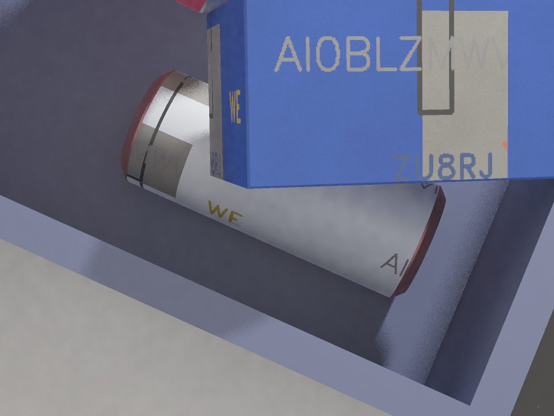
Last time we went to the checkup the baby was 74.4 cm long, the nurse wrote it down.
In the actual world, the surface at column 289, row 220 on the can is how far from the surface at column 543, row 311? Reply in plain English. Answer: About 11.7 cm, straight-line.
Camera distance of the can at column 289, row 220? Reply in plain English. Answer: That's 42.6 cm.
